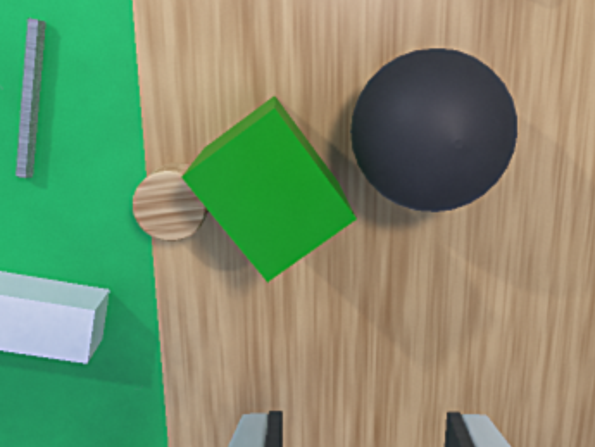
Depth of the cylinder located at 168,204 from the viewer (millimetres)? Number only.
235
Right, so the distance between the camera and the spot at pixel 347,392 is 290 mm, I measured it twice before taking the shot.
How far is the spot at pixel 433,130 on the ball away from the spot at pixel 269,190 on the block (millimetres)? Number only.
62
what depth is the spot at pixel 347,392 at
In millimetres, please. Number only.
290
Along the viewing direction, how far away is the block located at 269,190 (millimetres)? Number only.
191
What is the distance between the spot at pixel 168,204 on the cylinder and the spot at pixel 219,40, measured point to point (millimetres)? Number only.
76
